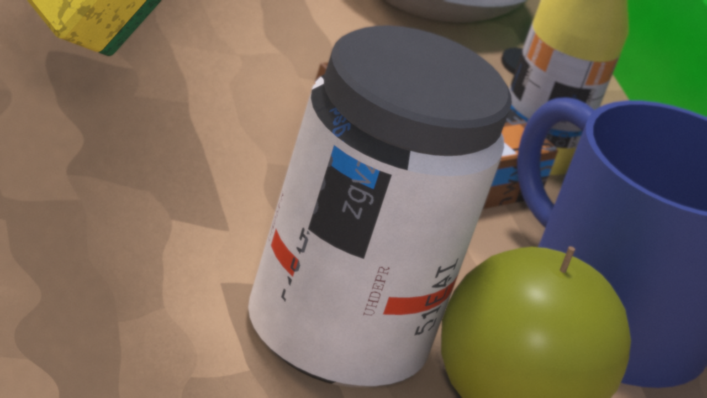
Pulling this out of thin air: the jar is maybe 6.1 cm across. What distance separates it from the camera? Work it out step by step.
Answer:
Real size ≈ 7.1 cm
Edge pixels: (286, 174), (470, 240)
Size in the image = sqrt((470 - 286)^2 + (240 - 174)^2) = 195 px
Focal length ≈ 1930 px
Distance from the camera = focal length * real size / size in the image = 1930 * 7.1 / 195 = 70.3 cm
